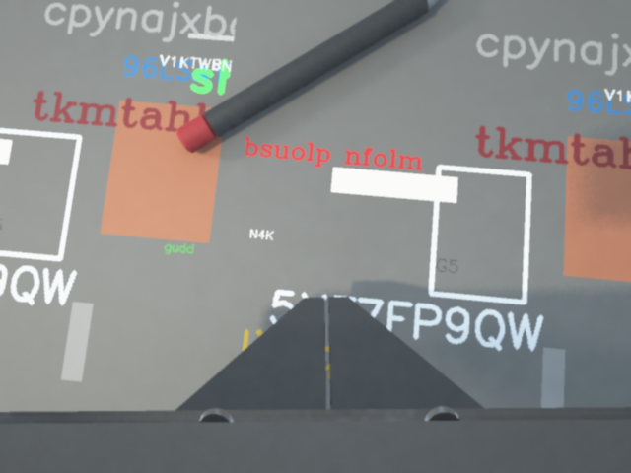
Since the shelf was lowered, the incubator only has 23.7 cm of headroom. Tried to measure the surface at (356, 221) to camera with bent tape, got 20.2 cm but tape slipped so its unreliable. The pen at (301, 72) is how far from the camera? 14 cm.
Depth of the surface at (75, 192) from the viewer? 14.6 cm.
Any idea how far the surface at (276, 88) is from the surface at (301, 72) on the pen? 1 cm.
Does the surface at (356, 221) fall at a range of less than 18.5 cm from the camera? Yes.
